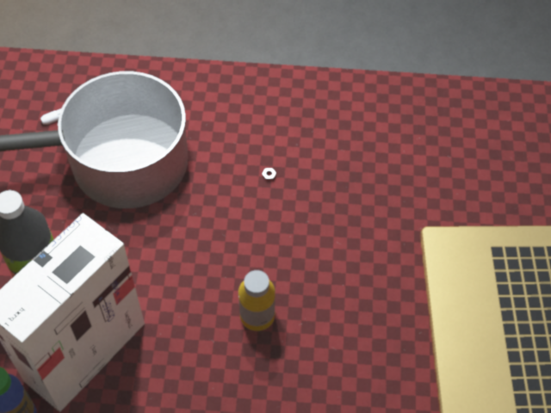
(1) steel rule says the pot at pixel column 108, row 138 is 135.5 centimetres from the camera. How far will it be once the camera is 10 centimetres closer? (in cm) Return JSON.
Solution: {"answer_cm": 125.5}
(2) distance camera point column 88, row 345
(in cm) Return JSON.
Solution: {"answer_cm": 109.8}
